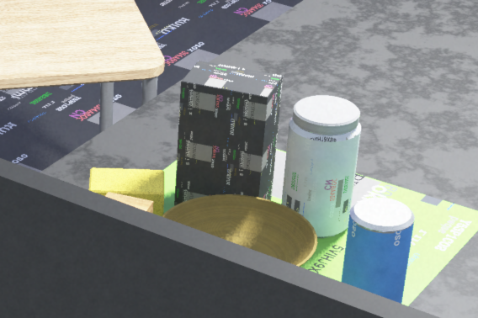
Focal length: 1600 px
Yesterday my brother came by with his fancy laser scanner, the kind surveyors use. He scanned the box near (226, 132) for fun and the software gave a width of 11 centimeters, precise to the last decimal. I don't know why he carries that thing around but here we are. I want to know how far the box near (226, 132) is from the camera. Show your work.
Actual size ≈ 11.0 cm (your figure)
Edge pixels: (179, 132), (276, 141)
Size in pixels = sqrt((276 - 179)^2 + (141 - 132)^2) = 97 px
Distance = focal length * actual size / size in pixels = 1600 * 11.0 / 97 = 181.4 cm
